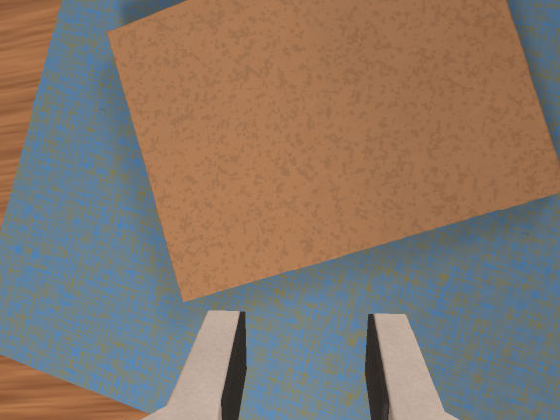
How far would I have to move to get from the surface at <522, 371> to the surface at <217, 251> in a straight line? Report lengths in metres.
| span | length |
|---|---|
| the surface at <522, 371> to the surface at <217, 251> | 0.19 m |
0.19 m.
